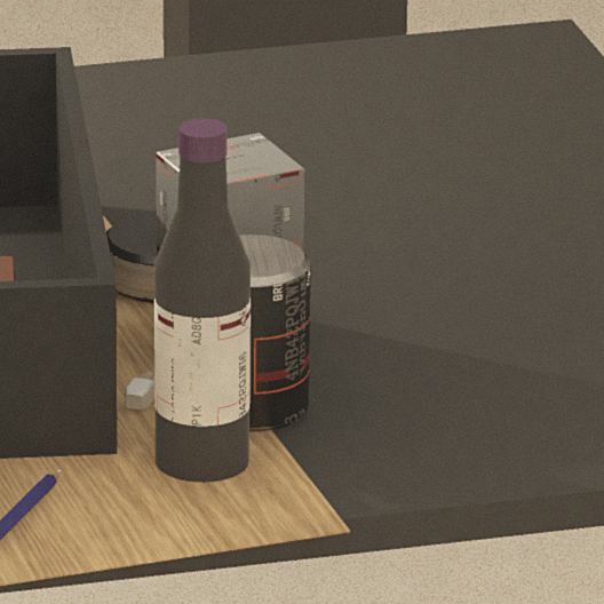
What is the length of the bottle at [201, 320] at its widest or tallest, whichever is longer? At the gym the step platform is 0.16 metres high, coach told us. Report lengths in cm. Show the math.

Distance ~ 298.1 cm
Edges: (202, 119), (202, 482)
Size in the image = 482 - 119 = 363 px
Focal length ~ 4770 px
Physical size = distance * size in the image / focal length = 298.1 * 363 / 4770 = 22.7 cm
